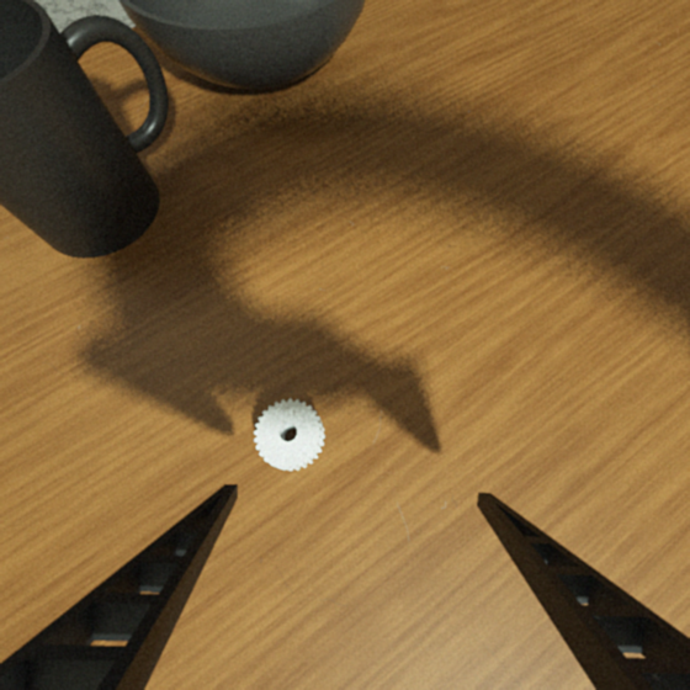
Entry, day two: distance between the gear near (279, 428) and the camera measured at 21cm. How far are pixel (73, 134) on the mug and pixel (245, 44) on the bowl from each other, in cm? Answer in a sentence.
It comes to 13.1cm.
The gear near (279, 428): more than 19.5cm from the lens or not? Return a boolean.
true
